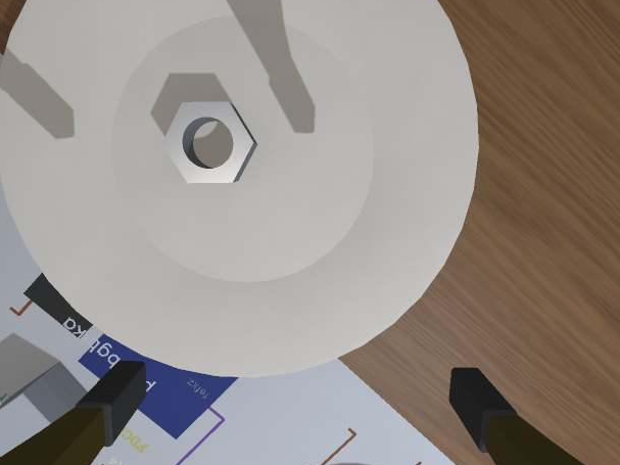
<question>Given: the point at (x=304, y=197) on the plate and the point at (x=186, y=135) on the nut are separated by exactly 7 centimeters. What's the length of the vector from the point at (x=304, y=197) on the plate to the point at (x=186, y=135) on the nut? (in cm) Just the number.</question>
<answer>7</answer>
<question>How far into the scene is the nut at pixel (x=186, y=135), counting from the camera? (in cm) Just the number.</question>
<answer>20.1</answer>
